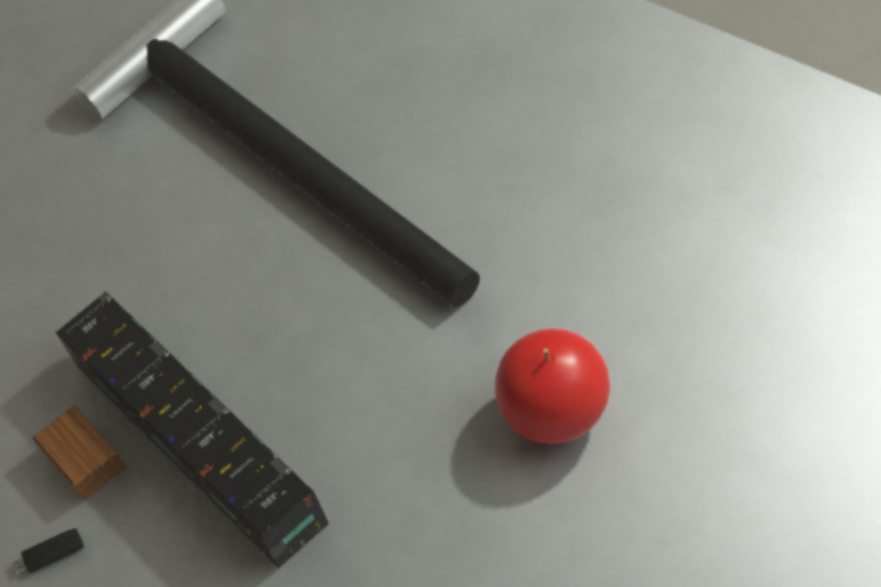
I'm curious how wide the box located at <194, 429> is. 42mm wide.
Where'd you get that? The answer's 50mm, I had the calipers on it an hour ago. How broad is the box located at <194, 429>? 50mm wide.
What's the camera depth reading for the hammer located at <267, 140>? The depth is 1328mm.
